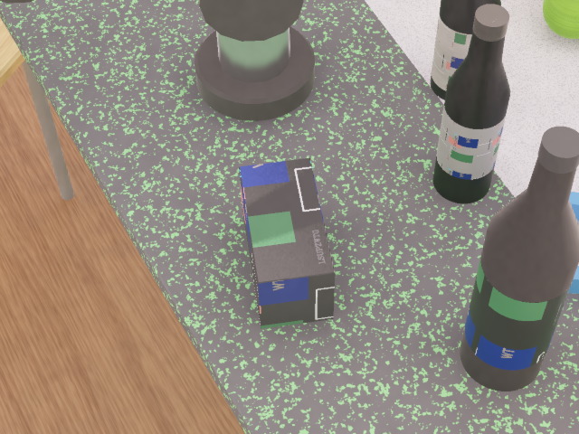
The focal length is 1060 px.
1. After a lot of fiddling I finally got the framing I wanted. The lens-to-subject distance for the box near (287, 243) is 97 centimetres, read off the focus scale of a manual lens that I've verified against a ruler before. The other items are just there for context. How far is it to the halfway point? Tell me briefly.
Going by the figure you gave, it's 48.5 centimetres.
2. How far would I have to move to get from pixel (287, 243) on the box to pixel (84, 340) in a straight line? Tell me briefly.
I get 118 centimetres.
